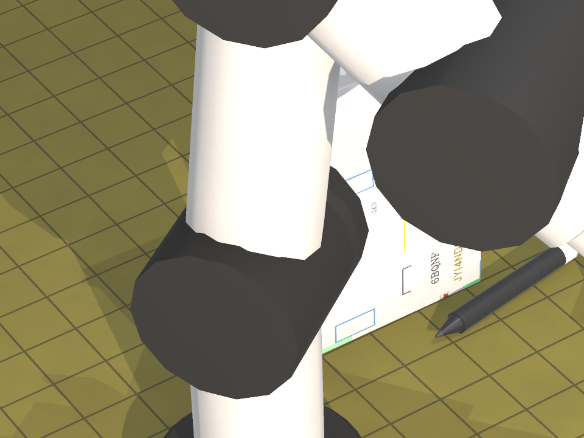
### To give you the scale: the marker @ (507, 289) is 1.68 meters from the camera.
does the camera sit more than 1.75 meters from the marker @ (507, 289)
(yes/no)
No

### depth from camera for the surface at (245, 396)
The camera is 1.43 meters from the surface at (245, 396).

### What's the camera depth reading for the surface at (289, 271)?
1.39 meters from the camera.

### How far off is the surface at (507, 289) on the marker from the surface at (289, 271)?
Straight line: 0.32 meters.

